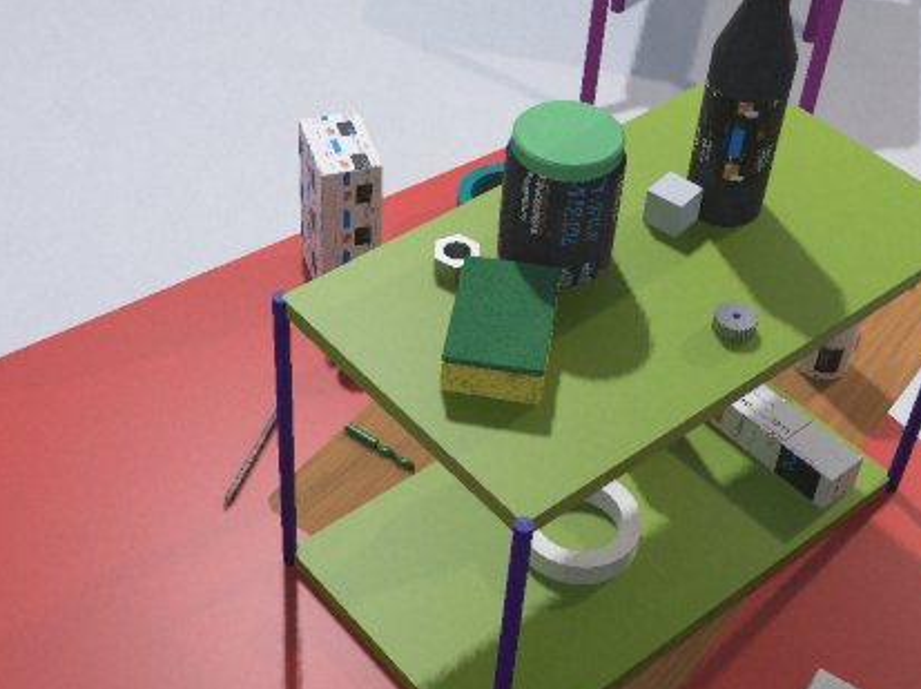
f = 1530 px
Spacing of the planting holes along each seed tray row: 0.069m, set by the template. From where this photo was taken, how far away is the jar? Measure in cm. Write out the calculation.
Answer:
Actual size ~ 11.6 cm
Edge pixels: (548, 264), (575, 101)
Size in the image = sqrt((575 - 548)**2 + (264 - 101)**2) = 165 px
Distance = focal length * actual size / size in the image = 1530 * 11.6 / 165 = 107.6 cm
